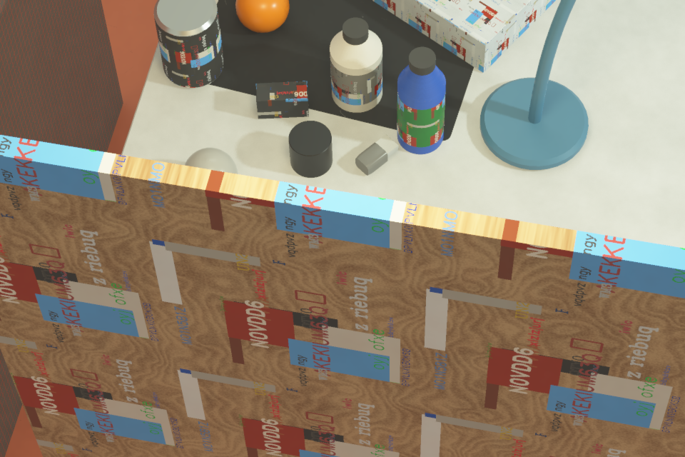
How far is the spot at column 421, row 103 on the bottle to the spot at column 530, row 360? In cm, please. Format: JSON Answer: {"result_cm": 50}
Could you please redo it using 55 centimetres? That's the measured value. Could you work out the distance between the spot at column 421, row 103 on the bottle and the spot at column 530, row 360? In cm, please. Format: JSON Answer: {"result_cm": 55}
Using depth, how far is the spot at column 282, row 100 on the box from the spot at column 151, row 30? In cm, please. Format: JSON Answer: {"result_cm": 133}
